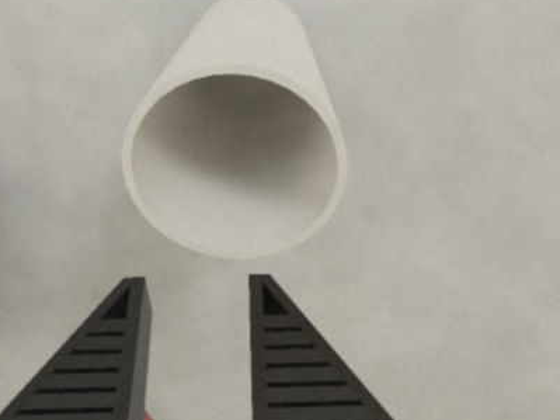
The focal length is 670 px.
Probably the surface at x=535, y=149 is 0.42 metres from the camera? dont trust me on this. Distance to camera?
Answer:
~0.327 metres
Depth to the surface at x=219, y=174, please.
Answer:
~0.262 metres
